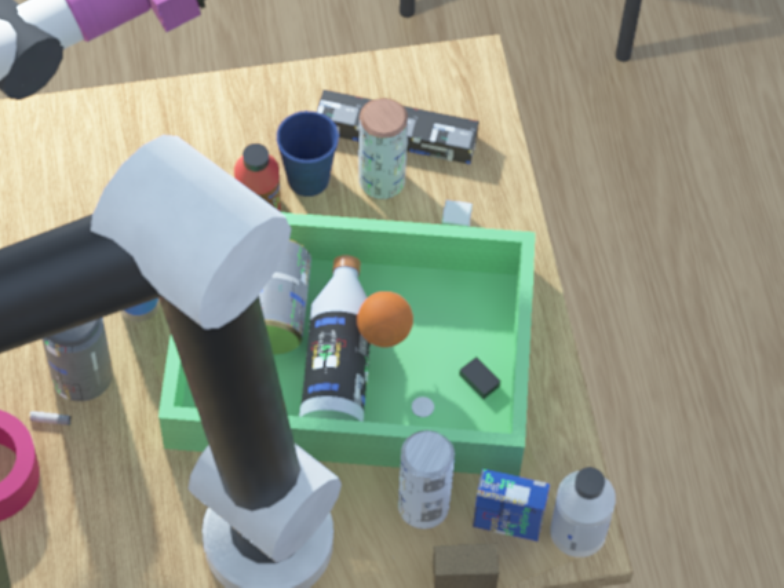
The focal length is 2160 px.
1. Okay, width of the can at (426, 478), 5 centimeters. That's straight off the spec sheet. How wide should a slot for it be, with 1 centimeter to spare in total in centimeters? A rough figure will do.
6 centimeters
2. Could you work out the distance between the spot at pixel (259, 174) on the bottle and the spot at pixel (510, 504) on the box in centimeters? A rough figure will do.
46 centimeters
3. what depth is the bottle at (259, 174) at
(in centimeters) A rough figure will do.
232 centimeters
